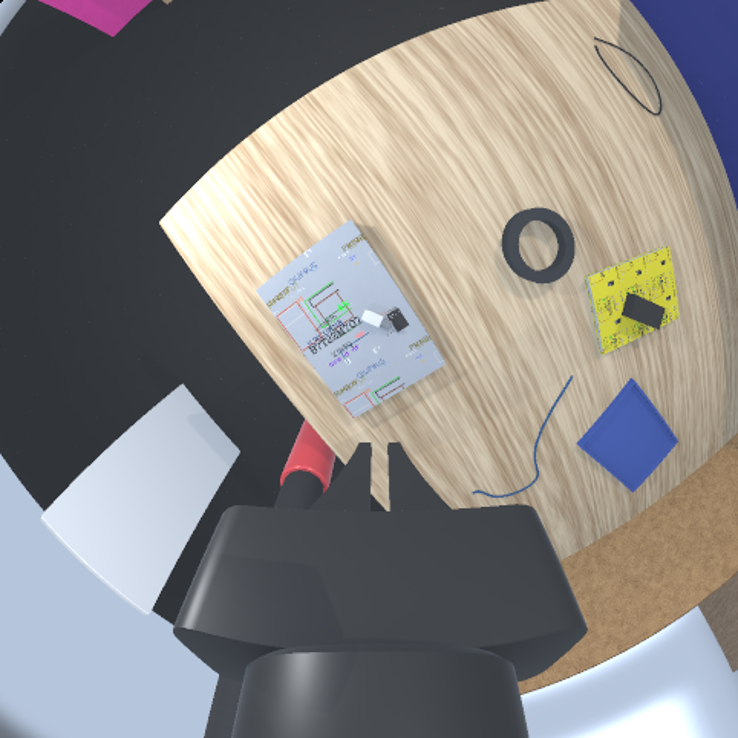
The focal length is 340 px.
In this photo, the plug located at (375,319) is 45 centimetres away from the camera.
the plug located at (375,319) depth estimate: 45 centimetres
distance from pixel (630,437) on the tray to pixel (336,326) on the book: 62 centimetres
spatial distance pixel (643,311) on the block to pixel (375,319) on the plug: 44 centimetres
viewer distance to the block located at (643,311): 41 centimetres
